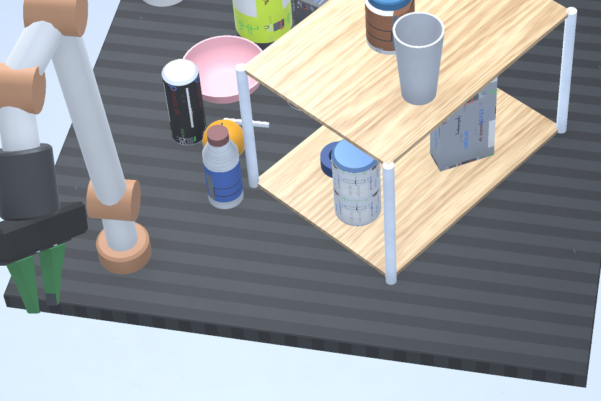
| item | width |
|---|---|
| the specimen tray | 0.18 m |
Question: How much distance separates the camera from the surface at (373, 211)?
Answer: 2.42 m or so.

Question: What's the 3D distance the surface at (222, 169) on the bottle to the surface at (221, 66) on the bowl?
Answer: I'd say 0.29 m.

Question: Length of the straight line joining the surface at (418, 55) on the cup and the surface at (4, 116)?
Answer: My estimate is 0.53 m.

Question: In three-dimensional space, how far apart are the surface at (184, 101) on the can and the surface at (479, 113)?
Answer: Somewhere around 0.42 m.

